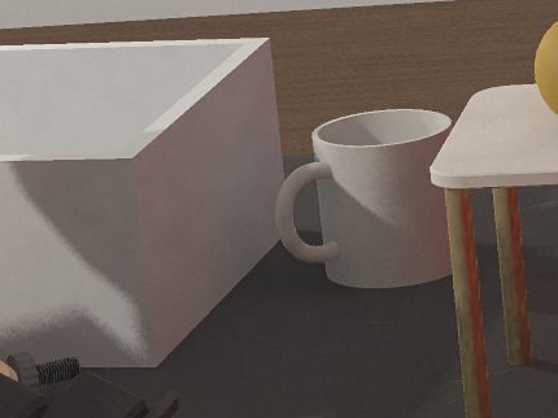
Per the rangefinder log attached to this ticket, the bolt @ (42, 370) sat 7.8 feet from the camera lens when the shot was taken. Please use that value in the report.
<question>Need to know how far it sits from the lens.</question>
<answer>7.8 feet</answer>
